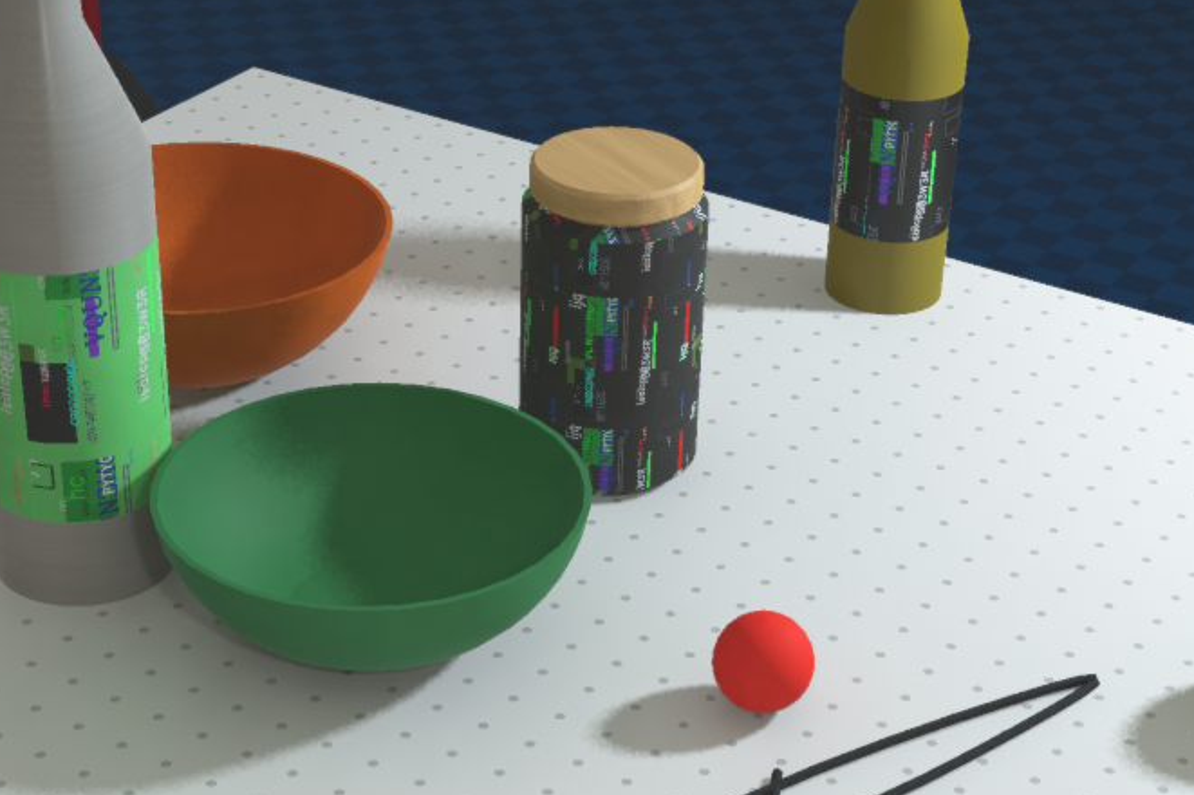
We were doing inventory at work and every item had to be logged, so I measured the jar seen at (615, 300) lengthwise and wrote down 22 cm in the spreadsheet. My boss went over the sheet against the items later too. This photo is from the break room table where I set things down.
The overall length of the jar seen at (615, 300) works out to 22 cm.
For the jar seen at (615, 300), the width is 10.7 cm.
